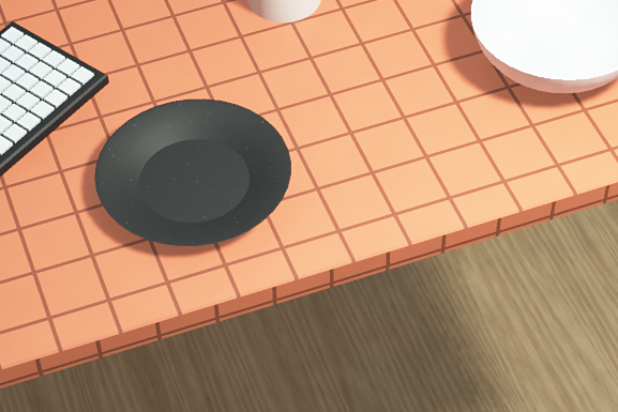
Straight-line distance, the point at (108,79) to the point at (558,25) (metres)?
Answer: 0.45
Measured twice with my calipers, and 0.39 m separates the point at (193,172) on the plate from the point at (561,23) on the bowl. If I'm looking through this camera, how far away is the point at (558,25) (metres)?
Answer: 1.56
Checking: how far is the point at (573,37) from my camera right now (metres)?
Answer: 1.55
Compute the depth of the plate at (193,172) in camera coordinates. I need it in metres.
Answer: 1.45
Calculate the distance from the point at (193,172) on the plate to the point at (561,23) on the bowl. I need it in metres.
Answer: 0.39
